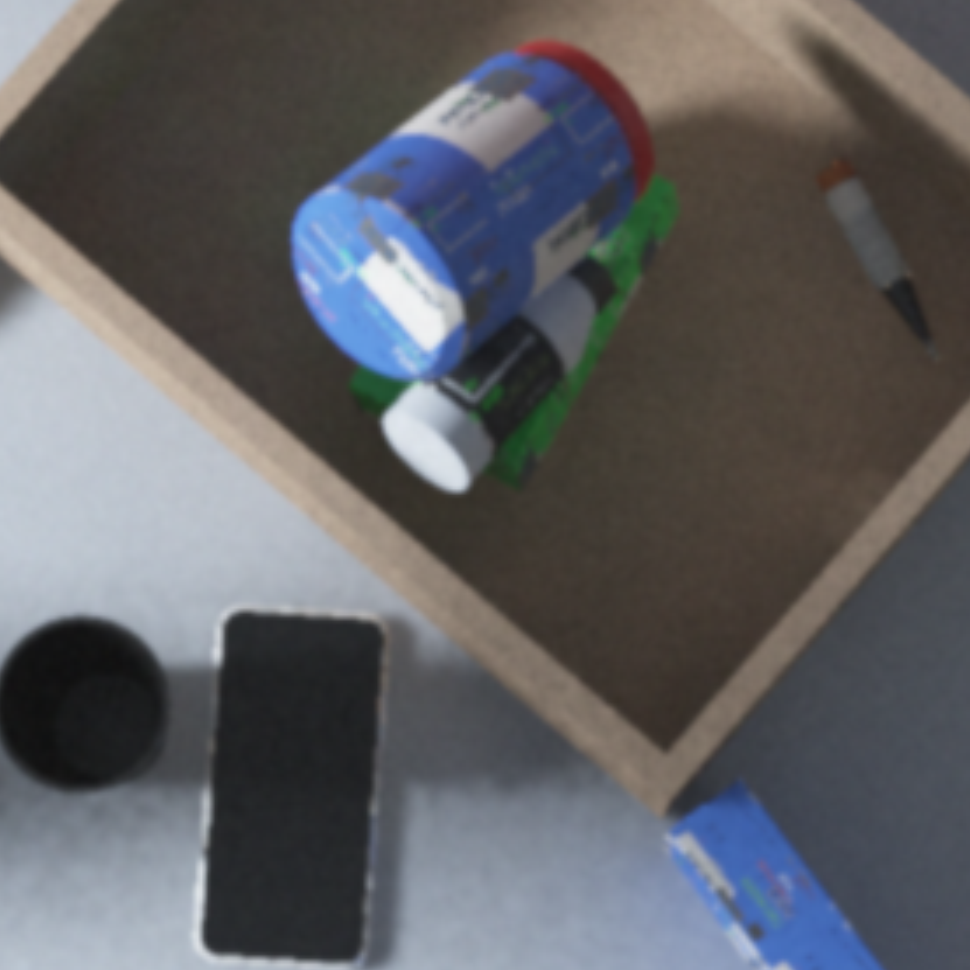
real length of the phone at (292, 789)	0.15 metres
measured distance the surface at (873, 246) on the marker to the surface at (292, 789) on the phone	0.34 metres
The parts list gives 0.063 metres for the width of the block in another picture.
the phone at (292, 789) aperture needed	0.07 metres
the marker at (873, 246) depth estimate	1.86 metres
